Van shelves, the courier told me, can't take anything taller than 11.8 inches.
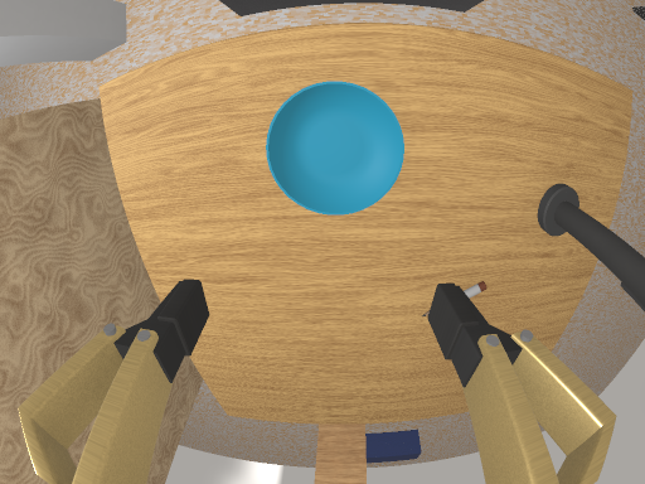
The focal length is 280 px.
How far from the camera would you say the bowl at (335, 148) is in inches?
13.2 inches

